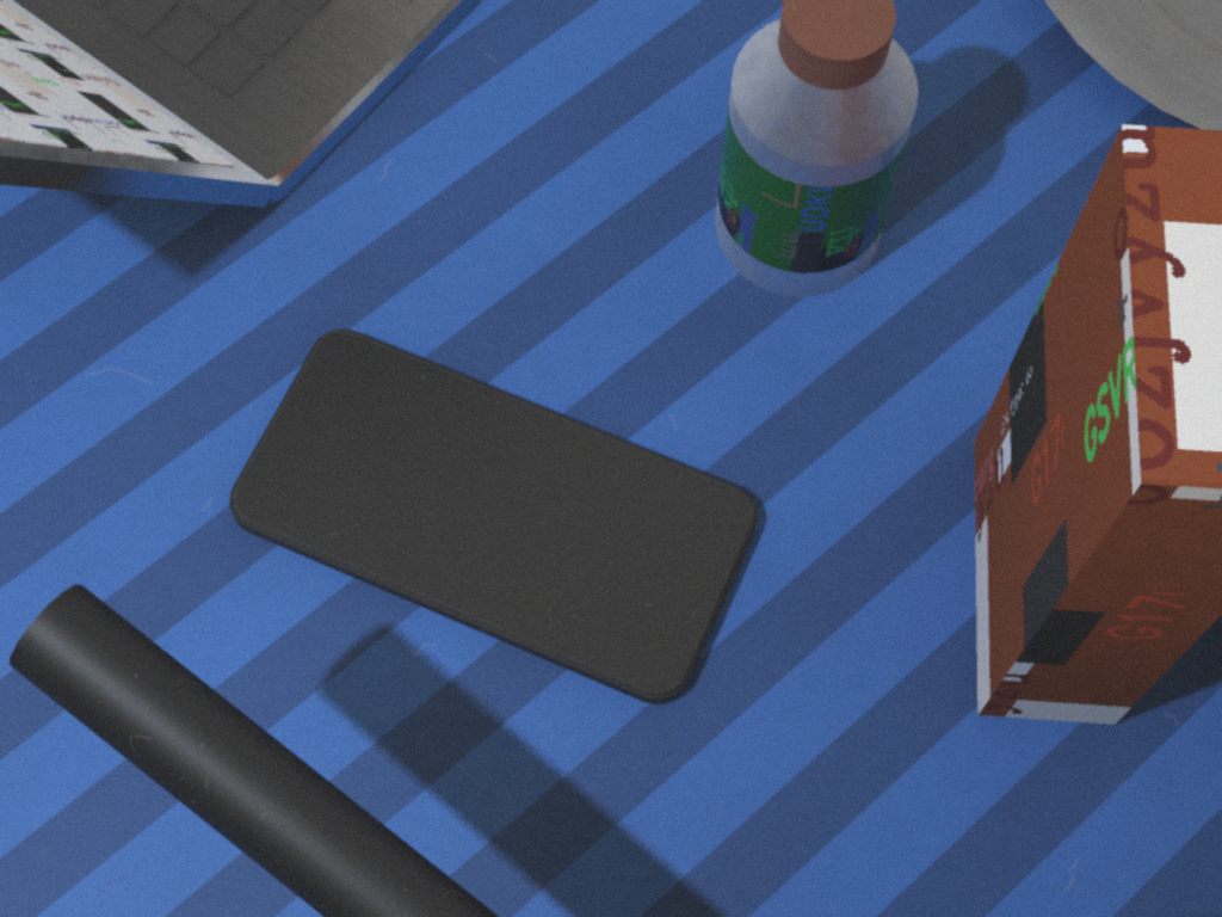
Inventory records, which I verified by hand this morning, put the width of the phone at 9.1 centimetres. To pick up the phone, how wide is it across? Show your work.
Real size ~ 9.1 cm (given)
So the width is 9.1 cm.
